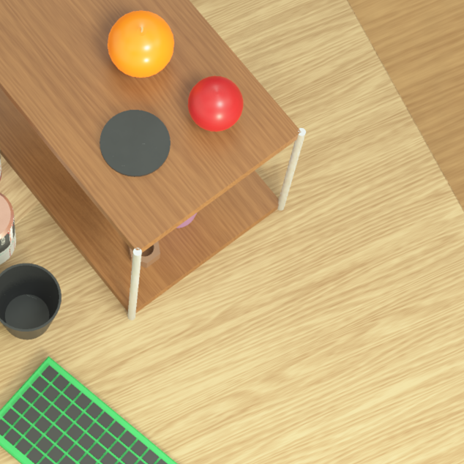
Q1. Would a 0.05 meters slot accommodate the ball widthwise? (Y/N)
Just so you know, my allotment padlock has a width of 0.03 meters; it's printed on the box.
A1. N

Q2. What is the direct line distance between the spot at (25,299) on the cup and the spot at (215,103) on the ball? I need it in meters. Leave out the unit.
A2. 0.43

